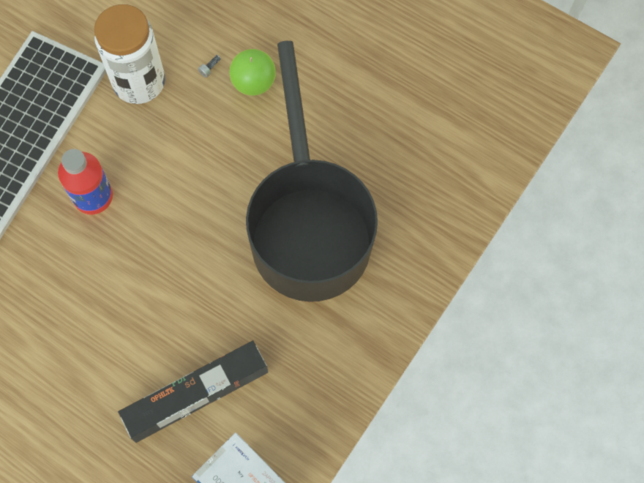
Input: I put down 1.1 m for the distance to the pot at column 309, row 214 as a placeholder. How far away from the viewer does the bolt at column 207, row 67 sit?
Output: 1.43 m
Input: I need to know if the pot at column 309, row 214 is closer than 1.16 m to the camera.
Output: no
